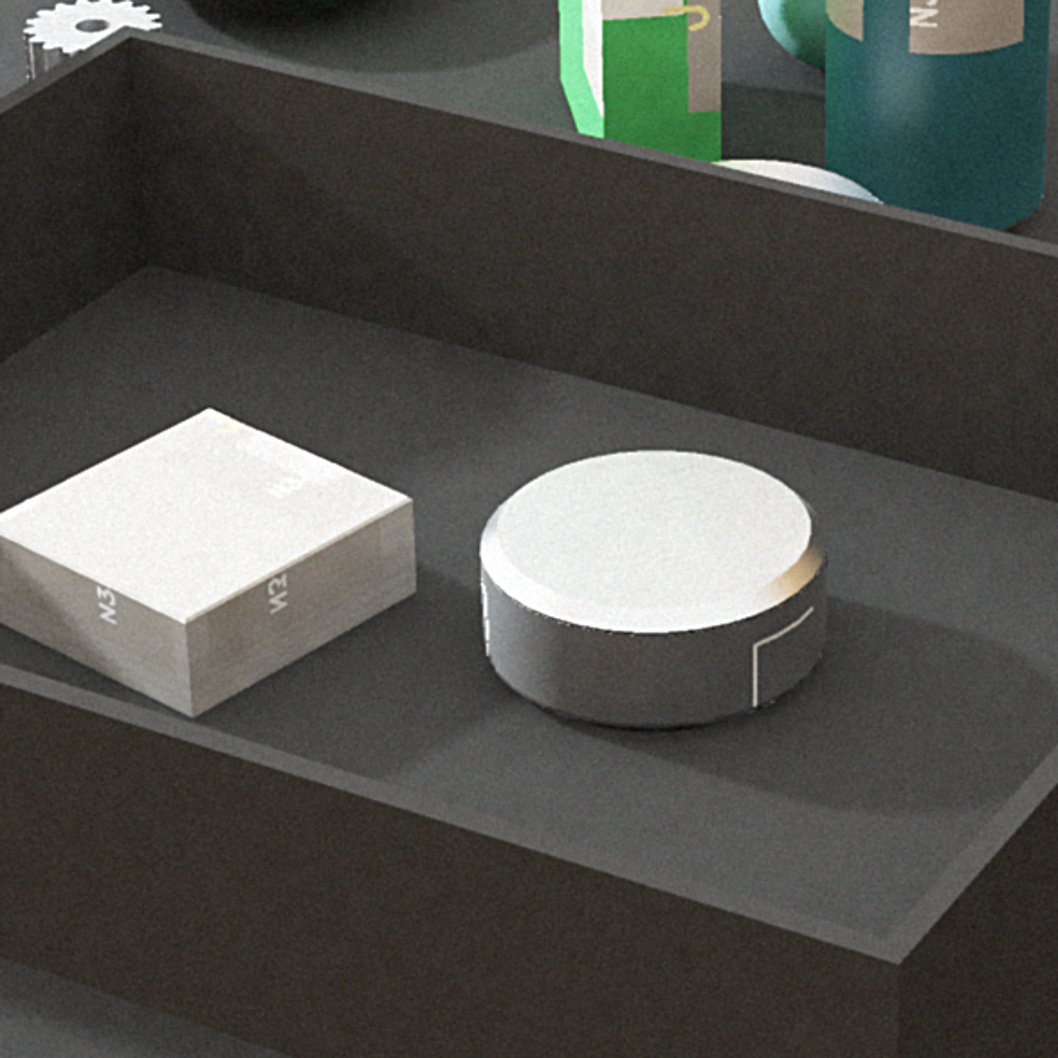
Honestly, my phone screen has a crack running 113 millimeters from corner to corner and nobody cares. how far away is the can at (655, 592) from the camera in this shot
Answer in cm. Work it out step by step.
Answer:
Physical size ≈ 8.4 cm
Edge pixels: (482, 591), (826, 591)
Size in the image = 826 - 482 = 344 px
Focal length ≈ 4300 px
Distance from the camera = focal length × physical size / size in the image = 4300 × 8.4 / 344 = 105.0 cm
